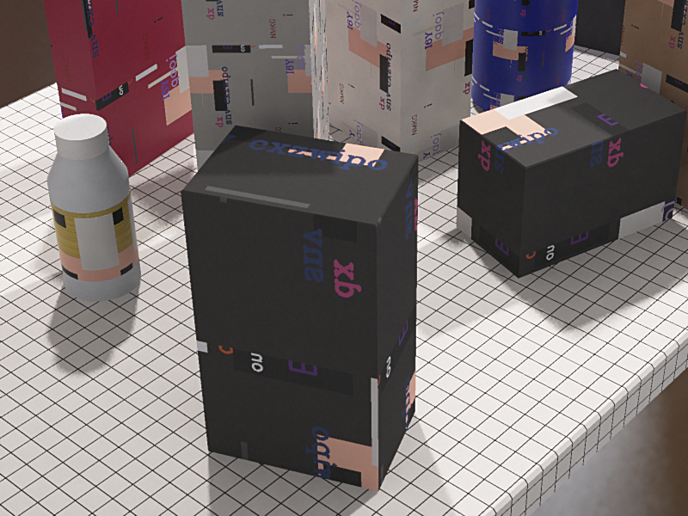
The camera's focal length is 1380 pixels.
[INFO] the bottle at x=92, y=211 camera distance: 80 cm
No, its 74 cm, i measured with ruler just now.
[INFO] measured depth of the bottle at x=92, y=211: 74 cm
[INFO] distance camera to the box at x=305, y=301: 59.7 cm
